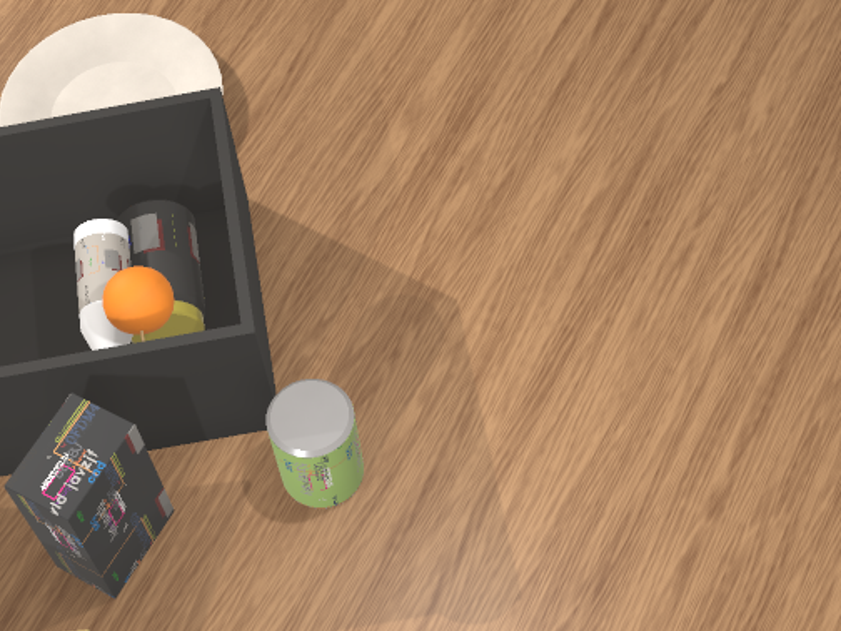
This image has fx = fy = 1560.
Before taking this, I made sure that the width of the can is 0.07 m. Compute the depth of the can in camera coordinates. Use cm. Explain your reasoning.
Real size ≈ 7.0 cm (given)
Edge pixels: (275, 451), (358, 435)
Apparent size = √((358 - 275)² + (451 - 435)²) = 85 px
Depth = focal length × real size / apparent size = 1560 × 7.0 / 85 = 128.5 cm
